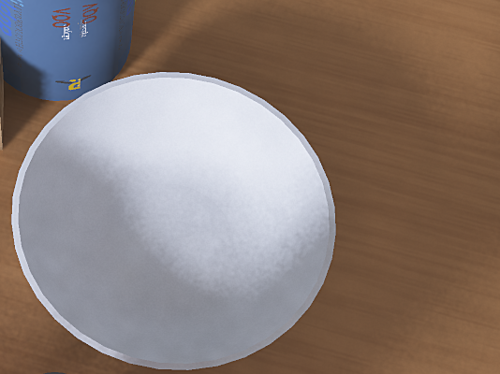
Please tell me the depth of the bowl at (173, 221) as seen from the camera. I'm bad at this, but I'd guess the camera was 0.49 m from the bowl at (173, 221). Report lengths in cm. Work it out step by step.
Real span ≈ 15.0 cm
Opposite edges: (15, 189), (333, 252)
Apparent span = √((333 - 15)² + (252 - 189)²) = 324 px
Focal length ≈ 1450 px
Distance from the camera = focal length · real span / apparent span = 1450 · 15.0 / 324 = 67.1 cm
